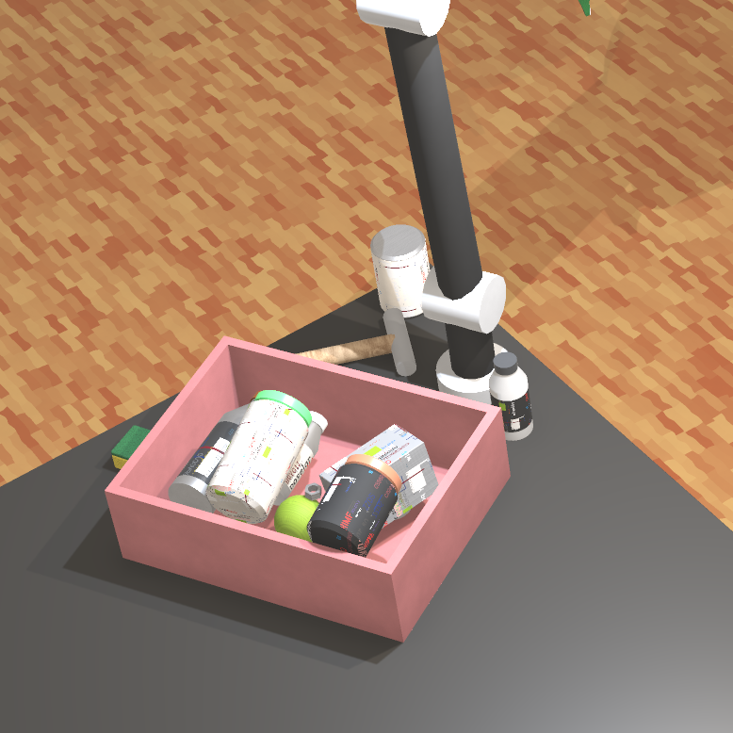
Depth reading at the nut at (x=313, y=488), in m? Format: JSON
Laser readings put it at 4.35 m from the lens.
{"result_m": 4.35}

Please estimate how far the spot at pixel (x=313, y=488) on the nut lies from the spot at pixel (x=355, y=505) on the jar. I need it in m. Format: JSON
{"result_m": 0.21}

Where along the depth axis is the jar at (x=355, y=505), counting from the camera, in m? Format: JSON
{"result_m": 4.15}

